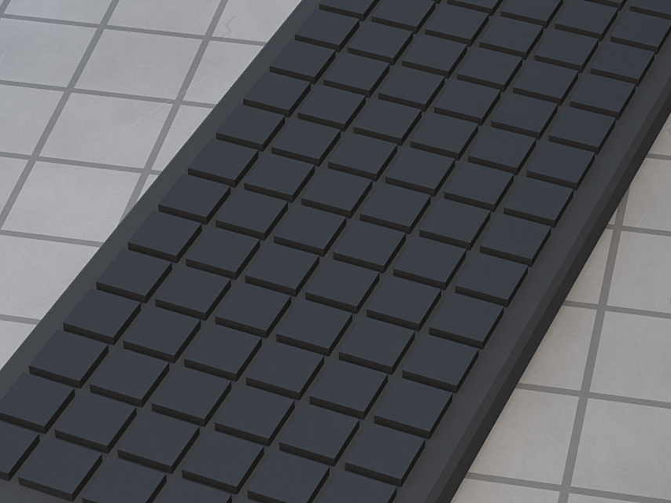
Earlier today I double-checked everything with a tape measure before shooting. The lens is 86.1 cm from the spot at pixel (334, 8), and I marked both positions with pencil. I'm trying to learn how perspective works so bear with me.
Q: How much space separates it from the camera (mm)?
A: Using the given value, 861 millimeters.
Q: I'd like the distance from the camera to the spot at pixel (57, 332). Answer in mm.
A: The camera is 726 millimeters from the spot at pixel (57, 332).
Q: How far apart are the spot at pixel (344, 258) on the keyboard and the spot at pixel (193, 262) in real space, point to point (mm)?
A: 49 millimeters
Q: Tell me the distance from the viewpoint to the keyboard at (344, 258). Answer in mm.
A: 753 millimeters.
